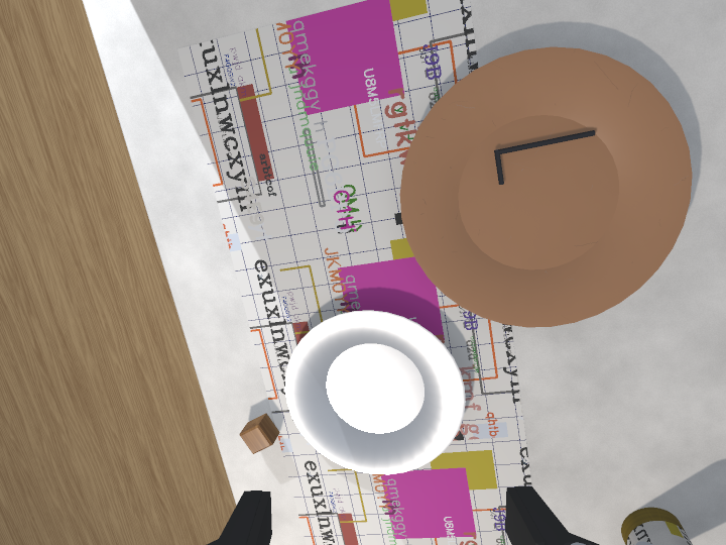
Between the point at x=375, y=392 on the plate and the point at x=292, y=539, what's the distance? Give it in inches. 7.2 inches
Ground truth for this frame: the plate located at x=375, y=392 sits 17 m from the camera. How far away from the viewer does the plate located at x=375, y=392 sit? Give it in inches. It looks closer to 16.8 inches, so I'd double-check that 17 m.
